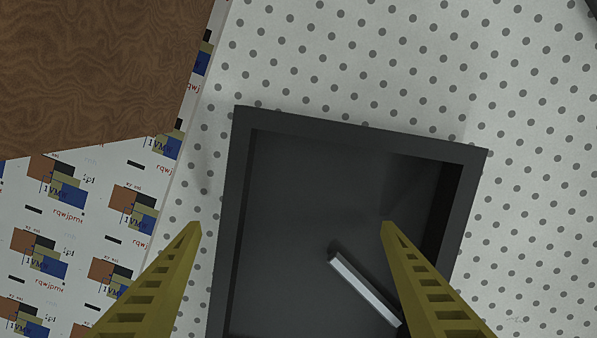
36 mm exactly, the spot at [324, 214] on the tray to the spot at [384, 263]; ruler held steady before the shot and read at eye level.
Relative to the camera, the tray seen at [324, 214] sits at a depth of 134 mm.
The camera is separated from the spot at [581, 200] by 133 mm.
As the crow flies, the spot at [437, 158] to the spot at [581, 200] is 78 mm.
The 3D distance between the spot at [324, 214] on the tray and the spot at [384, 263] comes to 36 mm.
